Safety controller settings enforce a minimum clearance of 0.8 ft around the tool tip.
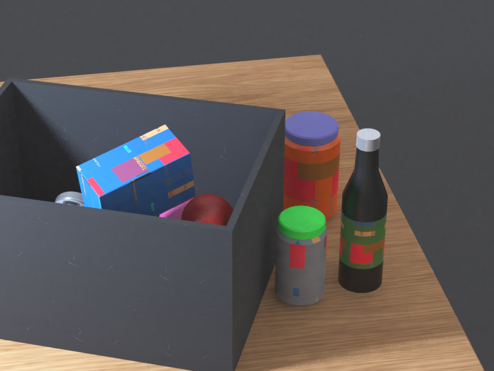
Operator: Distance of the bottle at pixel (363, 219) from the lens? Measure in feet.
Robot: 5.8 ft.
